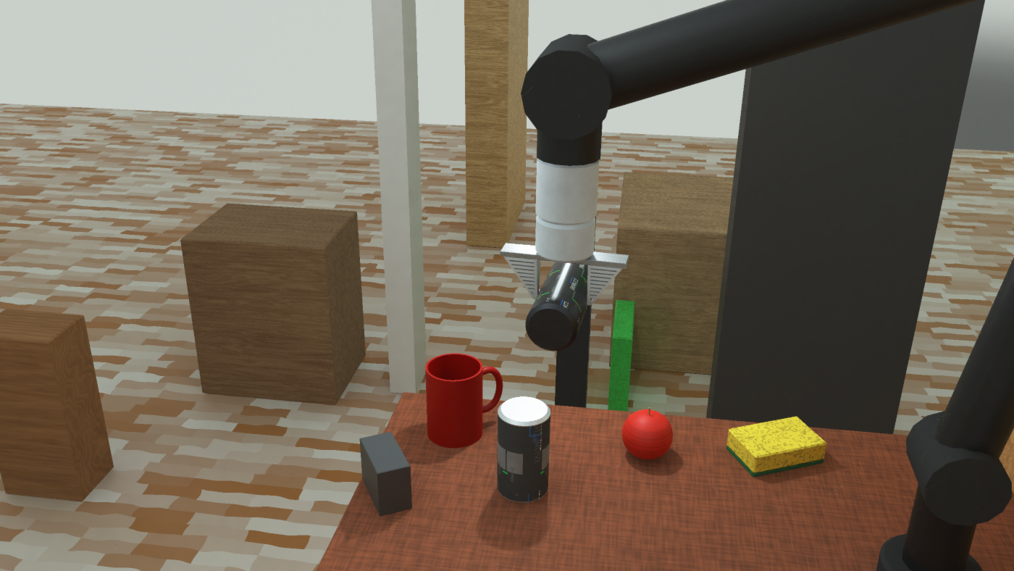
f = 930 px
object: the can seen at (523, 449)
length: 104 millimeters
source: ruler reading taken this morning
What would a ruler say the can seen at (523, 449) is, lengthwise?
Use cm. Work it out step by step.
Real size = 10.4 cm, as given
No estimate is needed, so the answer is 10.4 cm.
